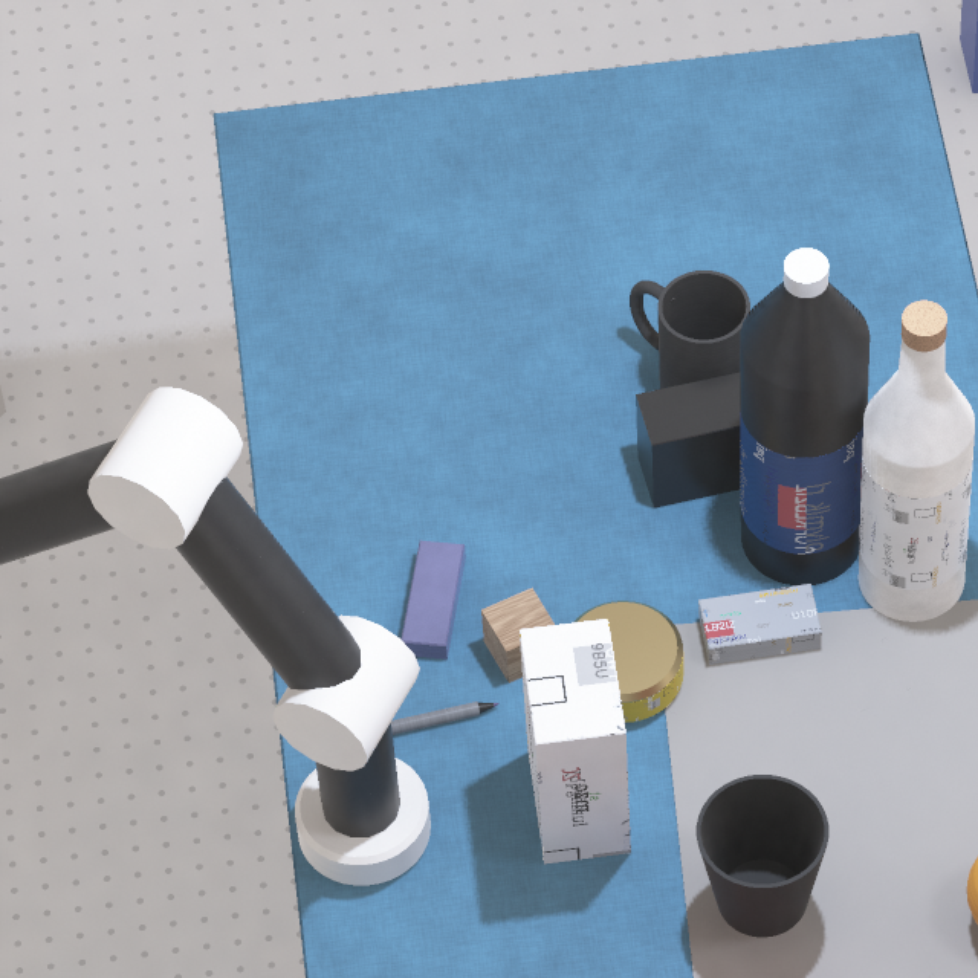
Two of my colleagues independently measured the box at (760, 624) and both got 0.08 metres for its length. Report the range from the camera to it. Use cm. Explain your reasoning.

Real span ~ 8.0 cm (as stated)
Endpoints: (702, 632), (816, 616)
Apparent span = sqrt((816 - 702)**2 + (632 - 616)**2) = 115 px
Focal length ~ 4560 px
Distance = focal length * real span / apparent span = 4560 * 8.0 / 115 = 317.2 cm
